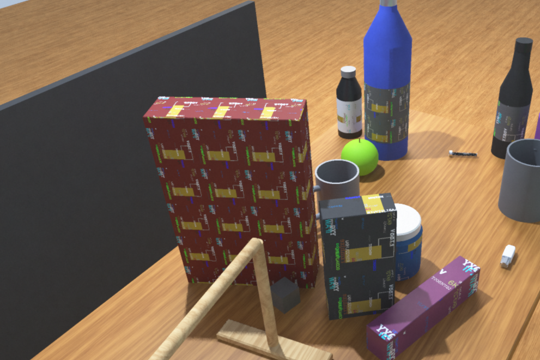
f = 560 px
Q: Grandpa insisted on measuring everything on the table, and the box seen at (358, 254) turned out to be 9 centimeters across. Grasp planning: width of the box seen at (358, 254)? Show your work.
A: Physical size = 9.0 cm (given)
Answer: 9.0 cm
